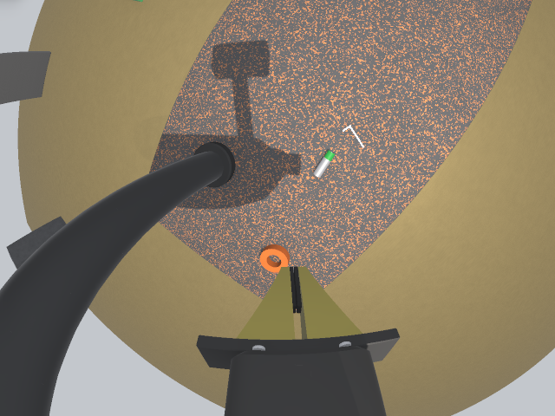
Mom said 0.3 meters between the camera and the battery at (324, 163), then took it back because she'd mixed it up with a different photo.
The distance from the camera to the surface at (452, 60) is 0.252 meters.
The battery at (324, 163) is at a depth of 0.372 meters.
